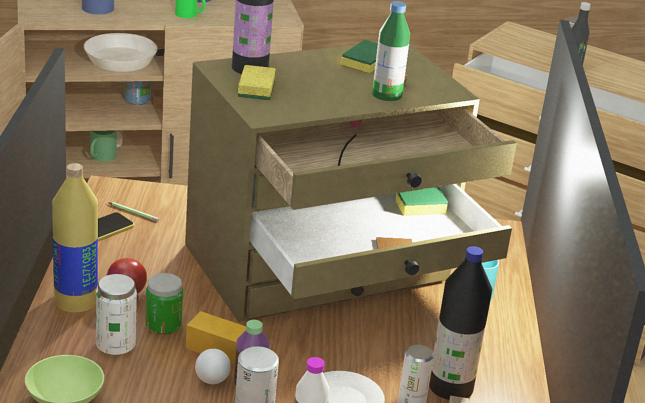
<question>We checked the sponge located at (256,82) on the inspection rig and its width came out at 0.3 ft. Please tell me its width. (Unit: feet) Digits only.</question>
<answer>0.3</answer>
